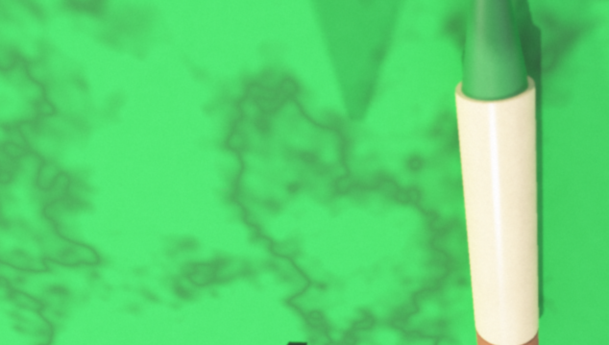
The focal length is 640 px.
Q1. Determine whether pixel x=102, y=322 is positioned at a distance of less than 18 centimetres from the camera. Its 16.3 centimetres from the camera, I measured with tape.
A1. Yes.

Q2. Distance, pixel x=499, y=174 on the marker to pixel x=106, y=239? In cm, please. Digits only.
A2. 8.9

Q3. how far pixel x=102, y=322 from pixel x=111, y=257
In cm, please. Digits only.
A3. 2.2

